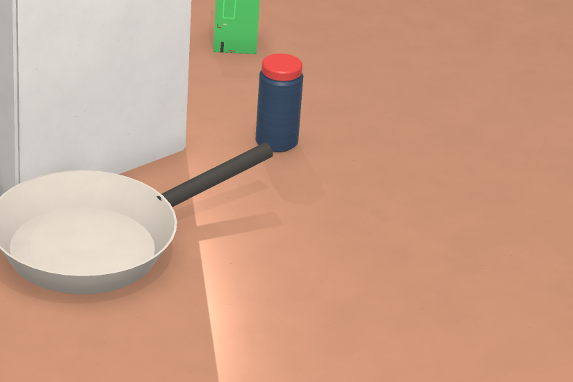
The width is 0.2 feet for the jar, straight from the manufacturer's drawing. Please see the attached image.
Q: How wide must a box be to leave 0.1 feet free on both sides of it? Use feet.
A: That comes to 0.4 feet.
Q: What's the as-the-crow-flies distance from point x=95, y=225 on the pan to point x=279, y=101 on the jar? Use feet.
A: 1.1 feet
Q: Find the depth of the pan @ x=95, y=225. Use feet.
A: It's 8.1 feet away.
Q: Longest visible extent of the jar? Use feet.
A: It's 0.5 feet long.
